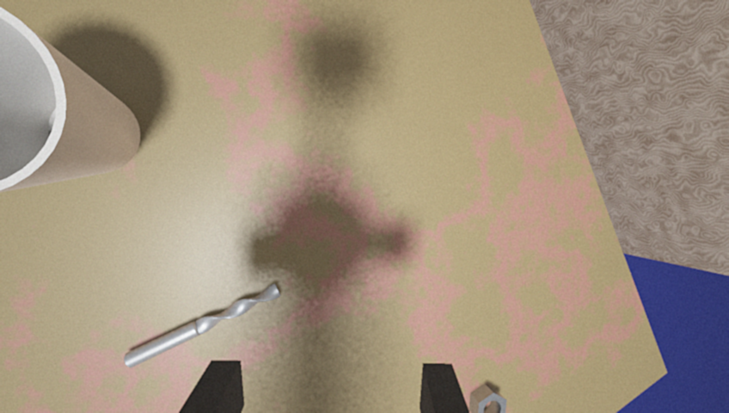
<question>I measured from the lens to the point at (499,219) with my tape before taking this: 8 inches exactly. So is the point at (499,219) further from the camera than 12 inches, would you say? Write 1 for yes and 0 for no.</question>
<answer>0</answer>
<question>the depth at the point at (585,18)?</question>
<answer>12 inches.</answer>
